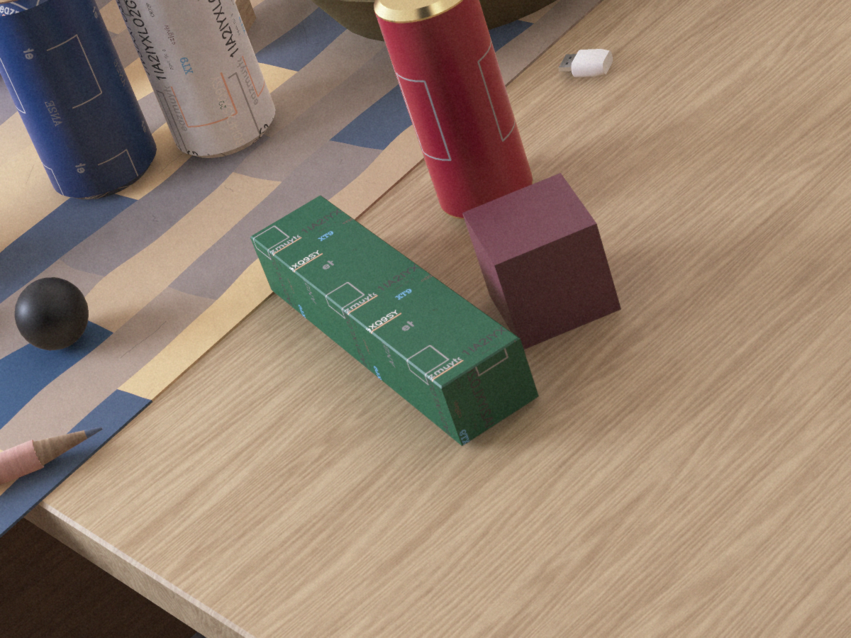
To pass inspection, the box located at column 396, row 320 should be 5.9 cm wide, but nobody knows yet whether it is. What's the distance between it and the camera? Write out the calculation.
Physical size ≈ 5.8 cm
Endpoints: (358, 360), (429, 273)
Apparent size = √((429 - 358)² + (360 - 273)²) = 112 px
Focal length ≈ 2130 px
Distance = focal length · physical size / apparent size = 2130 · 5.8 / 112 = 110.3 cm
